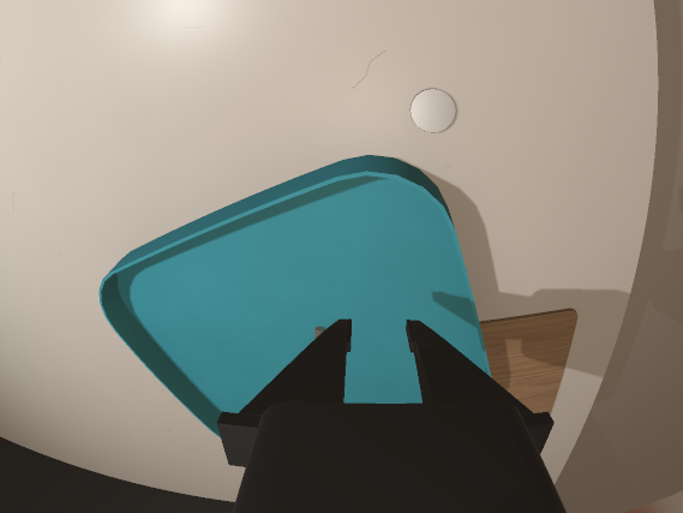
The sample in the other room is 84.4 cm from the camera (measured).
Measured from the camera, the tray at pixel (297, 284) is 24 cm away.
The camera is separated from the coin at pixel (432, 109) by 17.6 cm.
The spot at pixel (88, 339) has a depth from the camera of 31.9 cm.
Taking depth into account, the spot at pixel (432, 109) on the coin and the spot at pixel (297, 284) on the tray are 13.5 cm apart.
